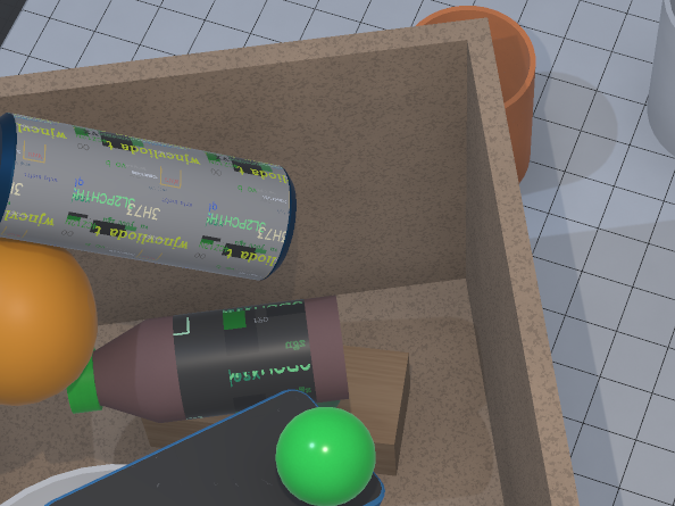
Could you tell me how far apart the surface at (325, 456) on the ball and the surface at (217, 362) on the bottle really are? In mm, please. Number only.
98
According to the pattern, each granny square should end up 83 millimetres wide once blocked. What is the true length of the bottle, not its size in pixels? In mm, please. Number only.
124
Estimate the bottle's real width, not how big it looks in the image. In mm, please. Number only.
48
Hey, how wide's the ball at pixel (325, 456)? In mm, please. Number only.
41
